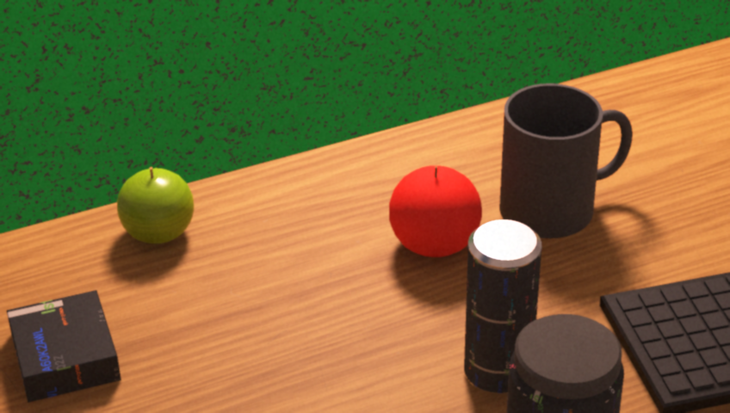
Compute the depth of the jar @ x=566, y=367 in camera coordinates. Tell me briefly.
Approximately 104.8 cm.
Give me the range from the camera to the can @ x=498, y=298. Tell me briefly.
Looks like 114.3 cm.
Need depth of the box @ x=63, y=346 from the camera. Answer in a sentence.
It's roughly 121.7 cm from the lens.
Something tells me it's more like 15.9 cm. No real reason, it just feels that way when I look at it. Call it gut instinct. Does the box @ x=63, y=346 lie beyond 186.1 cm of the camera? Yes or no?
No
